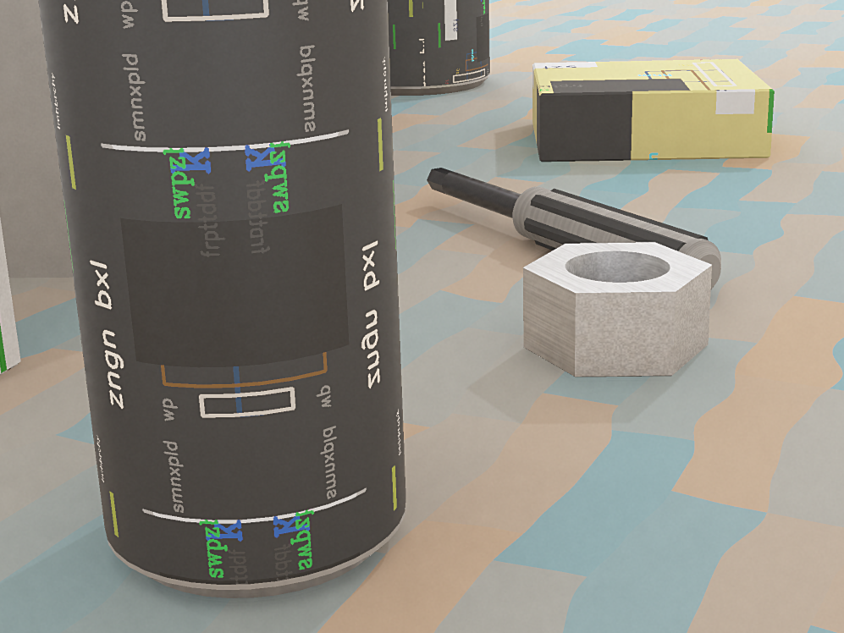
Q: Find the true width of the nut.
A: 4.4 centimeters
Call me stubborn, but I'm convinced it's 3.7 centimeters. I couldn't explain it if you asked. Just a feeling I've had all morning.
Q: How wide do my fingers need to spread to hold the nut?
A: 4.4 centimeters
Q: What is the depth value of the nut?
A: 30 centimeters
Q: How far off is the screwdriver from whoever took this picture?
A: 38.2 centimeters
